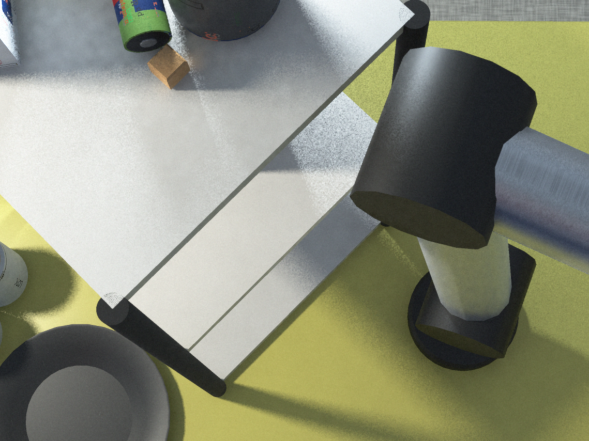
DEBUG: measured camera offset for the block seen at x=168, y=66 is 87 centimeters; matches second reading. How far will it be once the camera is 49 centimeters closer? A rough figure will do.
38 centimeters
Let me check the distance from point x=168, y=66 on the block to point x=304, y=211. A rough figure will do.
roughly 37 centimeters
